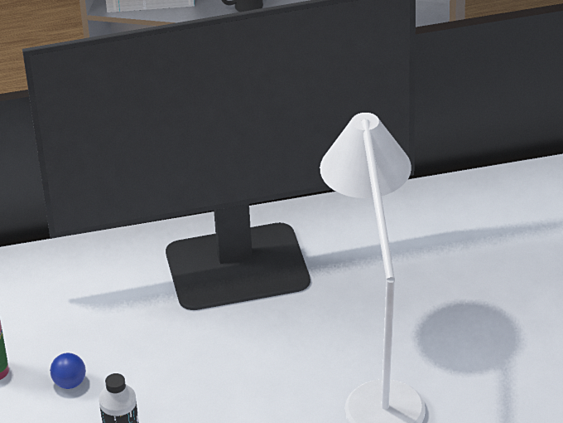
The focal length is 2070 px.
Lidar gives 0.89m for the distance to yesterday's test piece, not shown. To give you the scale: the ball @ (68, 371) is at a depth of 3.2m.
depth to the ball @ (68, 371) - 3.2m
